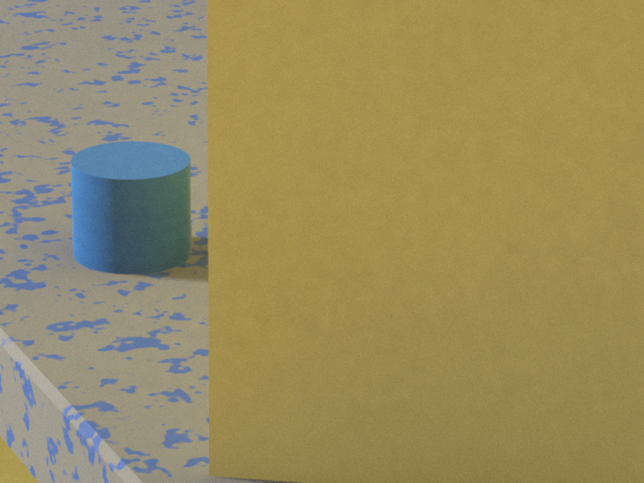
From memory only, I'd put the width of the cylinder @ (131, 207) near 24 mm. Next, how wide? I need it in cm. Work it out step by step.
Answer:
Distance from the camera ≈ 62.8 cm
Edges: (72, 208), (190, 207)
Apparent span = √((190 - 72)² + (208 - 207)²) = 118 px
Focal length ≈ 2390 px
Actual span = distance from the camera × apparent span / focal length = 62.8 × 118 / 2390 = 3.1 cm
